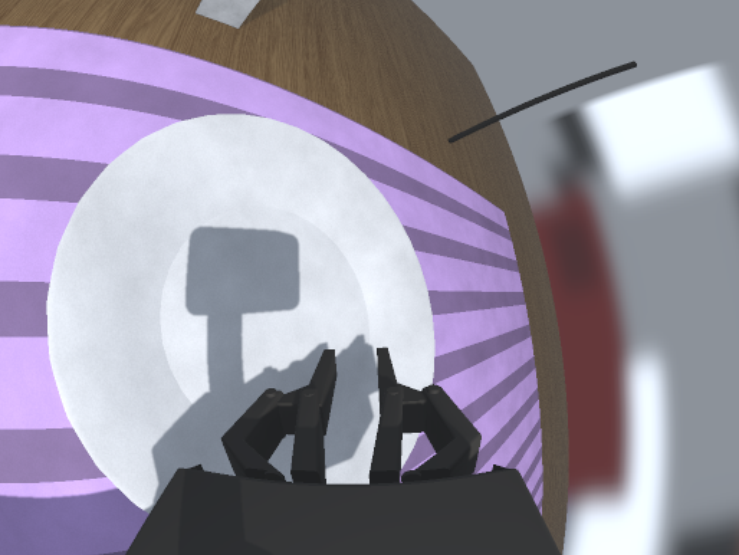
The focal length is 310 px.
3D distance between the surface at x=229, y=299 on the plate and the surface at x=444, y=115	266.4 centimeters
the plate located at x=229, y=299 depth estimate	13.5 centimeters
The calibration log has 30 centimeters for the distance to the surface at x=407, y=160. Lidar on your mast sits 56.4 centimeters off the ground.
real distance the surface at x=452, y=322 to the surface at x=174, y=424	24.4 centimeters
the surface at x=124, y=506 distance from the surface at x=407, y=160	34 centimeters
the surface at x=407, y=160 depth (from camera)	30 centimeters
